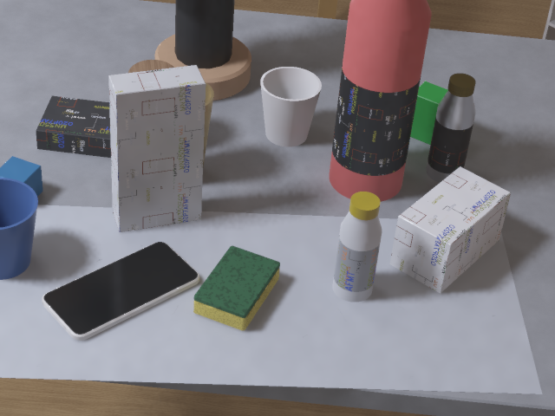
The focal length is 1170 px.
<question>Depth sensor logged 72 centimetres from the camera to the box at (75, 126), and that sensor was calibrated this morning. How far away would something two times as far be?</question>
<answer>144 centimetres</answer>
